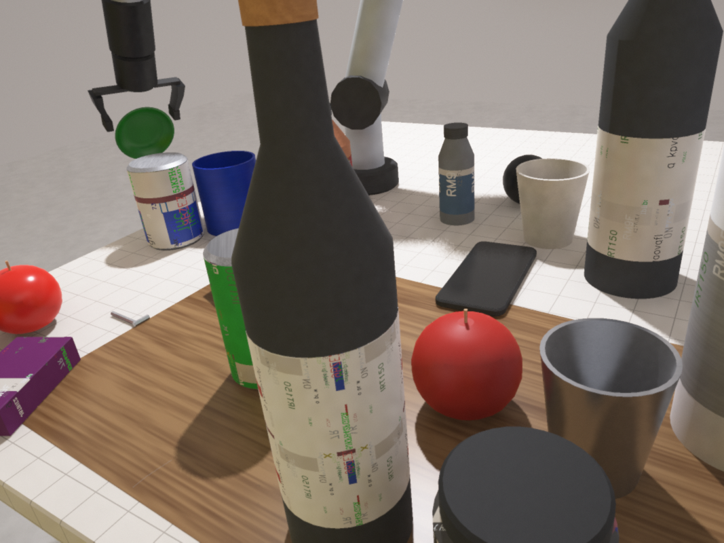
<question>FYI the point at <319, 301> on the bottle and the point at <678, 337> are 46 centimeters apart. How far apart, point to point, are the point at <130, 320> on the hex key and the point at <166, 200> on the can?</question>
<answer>22.5 centimeters</answer>
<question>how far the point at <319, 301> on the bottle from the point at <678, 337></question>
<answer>46 centimeters</answer>
